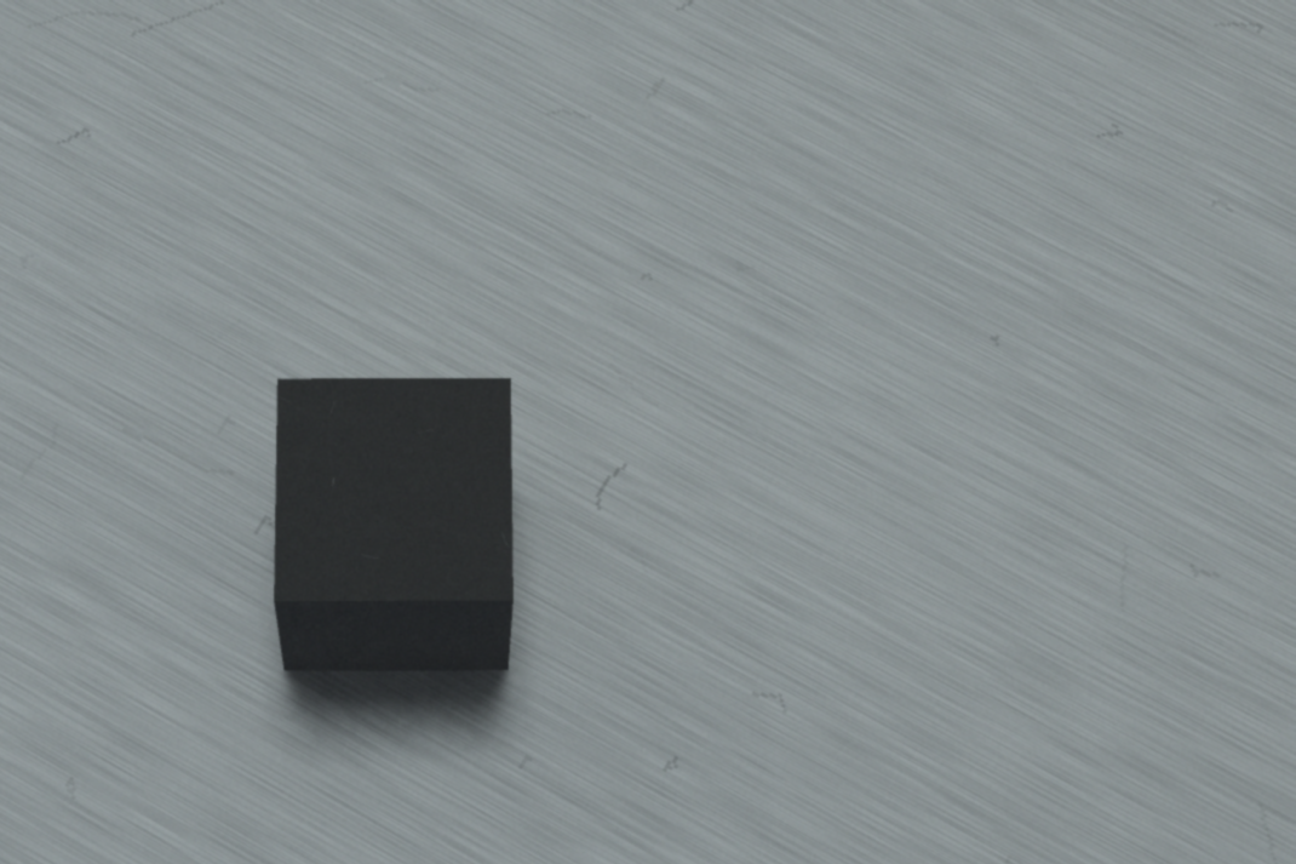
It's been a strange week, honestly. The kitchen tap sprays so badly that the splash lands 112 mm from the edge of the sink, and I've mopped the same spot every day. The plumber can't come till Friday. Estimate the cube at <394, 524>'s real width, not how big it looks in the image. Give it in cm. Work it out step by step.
Distance from the camera ≈ 48.7 cm
Edges: (275, 524), (511, 524)
Apparent size = 511 - 275 = 236 px
Focal length ≈ 3310 px
Actual size = distance from the camera * apparent size / focal length = 48.7 * 236 / 3310 = 3.5 cm
